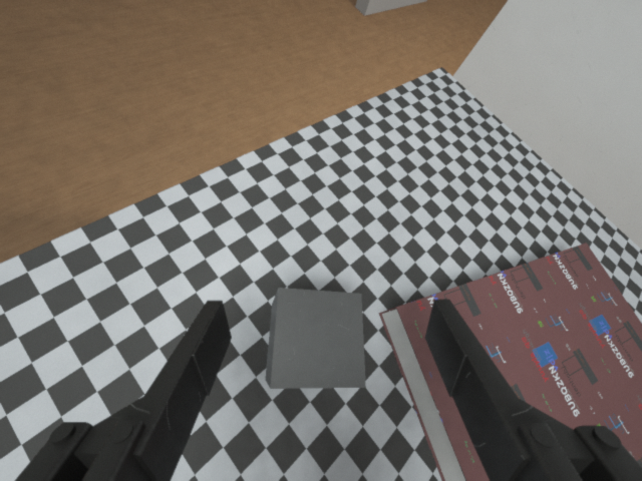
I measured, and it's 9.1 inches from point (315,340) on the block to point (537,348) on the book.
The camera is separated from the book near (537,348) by 10.1 inches.
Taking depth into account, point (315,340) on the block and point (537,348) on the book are 9.1 inches apart.
